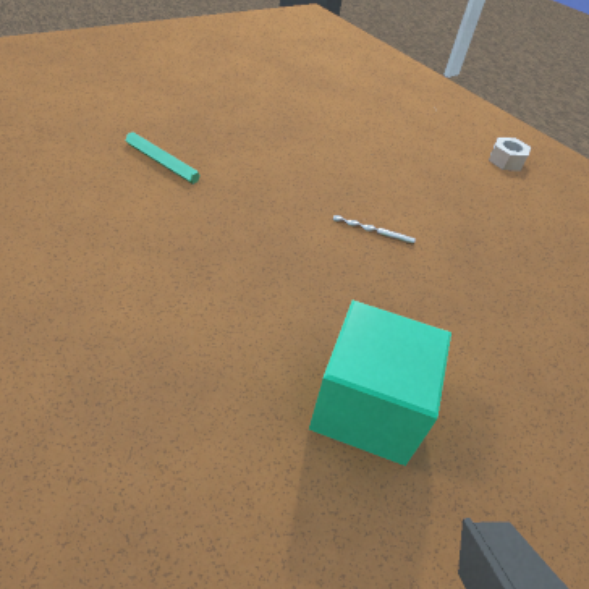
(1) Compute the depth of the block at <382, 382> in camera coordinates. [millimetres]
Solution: approx. 176 millimeters
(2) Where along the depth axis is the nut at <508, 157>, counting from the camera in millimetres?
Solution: approx. 371 millimeters
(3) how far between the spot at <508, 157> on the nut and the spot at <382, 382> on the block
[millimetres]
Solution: approx. 272 millimeters
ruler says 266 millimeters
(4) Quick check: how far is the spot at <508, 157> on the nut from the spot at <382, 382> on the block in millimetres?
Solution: 266 millimeters
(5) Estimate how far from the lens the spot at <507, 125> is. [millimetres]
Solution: approx. 425 millimeters
